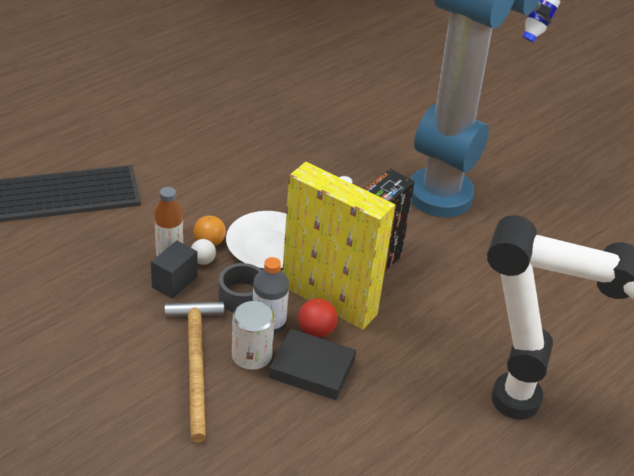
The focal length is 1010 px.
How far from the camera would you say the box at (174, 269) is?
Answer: About 6.3 feet
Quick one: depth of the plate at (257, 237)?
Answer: About 6.9 feet
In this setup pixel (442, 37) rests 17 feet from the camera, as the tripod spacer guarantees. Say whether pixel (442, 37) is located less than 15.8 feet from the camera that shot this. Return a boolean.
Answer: False
